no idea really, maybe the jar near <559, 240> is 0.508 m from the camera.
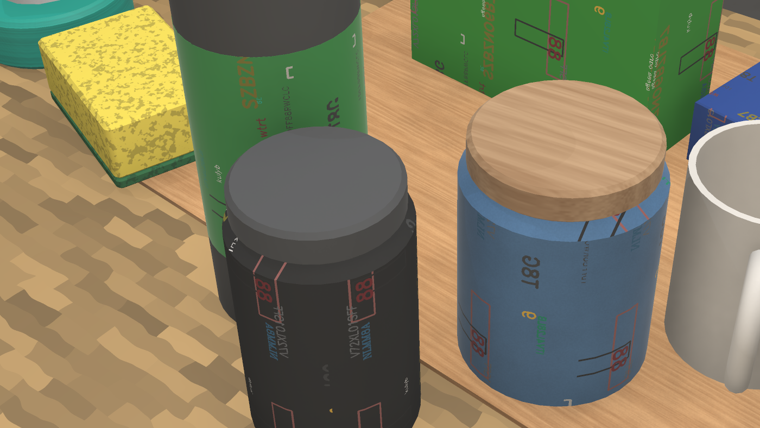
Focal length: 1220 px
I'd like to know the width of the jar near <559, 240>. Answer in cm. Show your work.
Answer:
Depth ≈ 48.7 cm
Opposite edges: (457, 228), (659, 257)
Size in pixels = √((659 − 457)² + (257 − 228)²) = 204 px
Actual size = depth × size in pixels ÷ focal length = 48.7 × 204 ÷ 1220 = 8.1 cm
